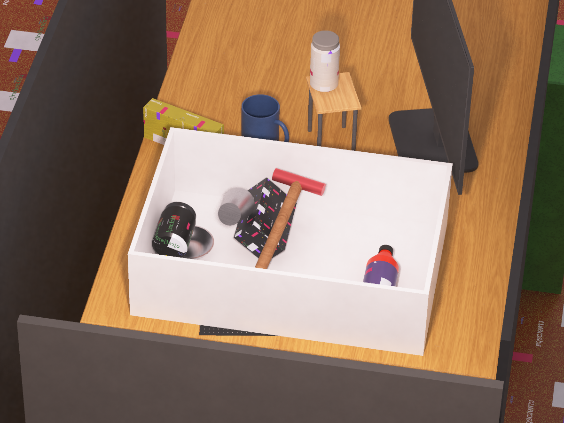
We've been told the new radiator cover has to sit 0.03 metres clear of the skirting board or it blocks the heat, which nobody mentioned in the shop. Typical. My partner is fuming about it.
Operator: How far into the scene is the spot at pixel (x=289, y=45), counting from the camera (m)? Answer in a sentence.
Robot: The camera is separated from the spot at pixel (x=289, y=45) by 5.18 metres.
